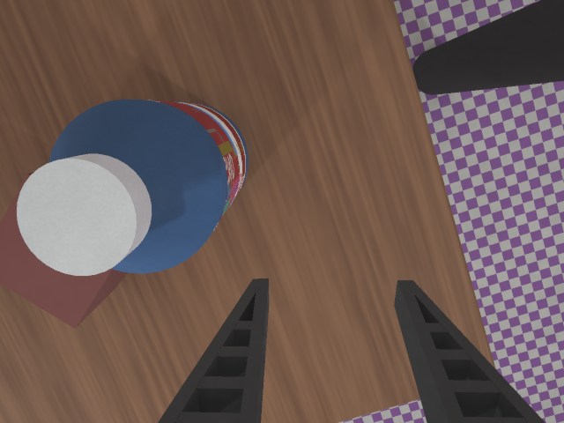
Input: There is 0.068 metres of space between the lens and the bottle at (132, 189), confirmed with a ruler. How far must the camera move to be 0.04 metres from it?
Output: 0.028 metres
